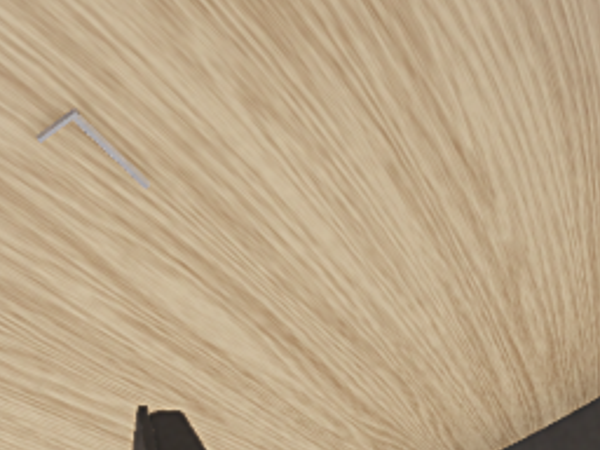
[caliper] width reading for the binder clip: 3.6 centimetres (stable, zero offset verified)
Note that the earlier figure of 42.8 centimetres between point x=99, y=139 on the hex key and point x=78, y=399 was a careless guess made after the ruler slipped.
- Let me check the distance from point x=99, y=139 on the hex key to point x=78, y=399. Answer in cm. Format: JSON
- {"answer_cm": 27.2}
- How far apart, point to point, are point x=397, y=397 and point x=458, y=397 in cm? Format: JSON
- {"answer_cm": 9.3}
